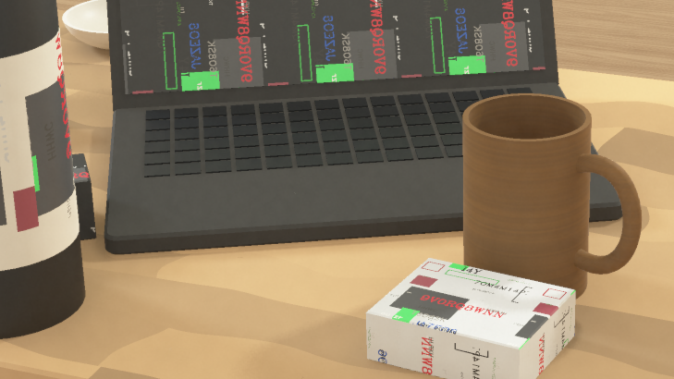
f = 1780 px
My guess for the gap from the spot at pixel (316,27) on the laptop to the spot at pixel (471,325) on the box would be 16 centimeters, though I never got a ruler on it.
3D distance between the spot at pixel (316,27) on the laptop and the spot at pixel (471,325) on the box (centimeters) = 40
